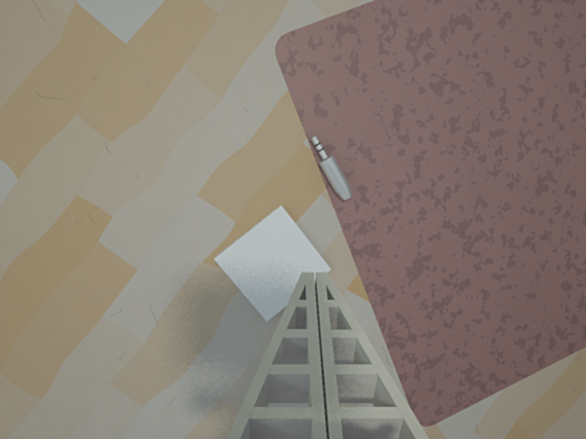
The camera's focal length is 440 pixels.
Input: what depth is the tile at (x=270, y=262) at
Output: ~0.25 metres
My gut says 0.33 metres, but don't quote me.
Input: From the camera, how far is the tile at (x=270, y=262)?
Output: ~0.25 metres
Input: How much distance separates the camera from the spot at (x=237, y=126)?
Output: ~0.24 metres
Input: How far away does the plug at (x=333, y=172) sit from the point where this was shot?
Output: ~0.24 metres
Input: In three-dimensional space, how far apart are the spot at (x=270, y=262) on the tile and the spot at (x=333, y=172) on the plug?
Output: ~0.06 metres
